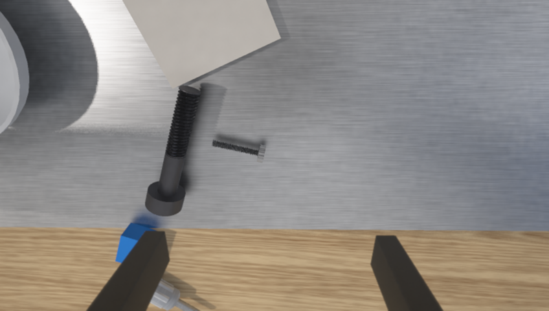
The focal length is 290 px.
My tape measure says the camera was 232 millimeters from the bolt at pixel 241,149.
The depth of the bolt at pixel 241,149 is 232 millimeters.
